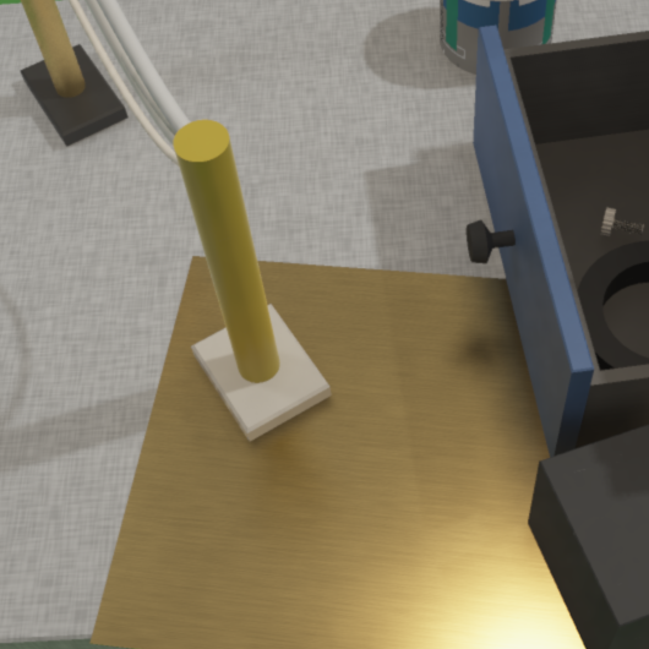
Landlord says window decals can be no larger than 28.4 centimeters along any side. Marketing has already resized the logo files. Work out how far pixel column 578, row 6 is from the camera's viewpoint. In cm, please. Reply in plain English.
I'd estimate 88.6 centimeters.
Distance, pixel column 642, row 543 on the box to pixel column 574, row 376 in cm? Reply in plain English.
~9.1 centimeters
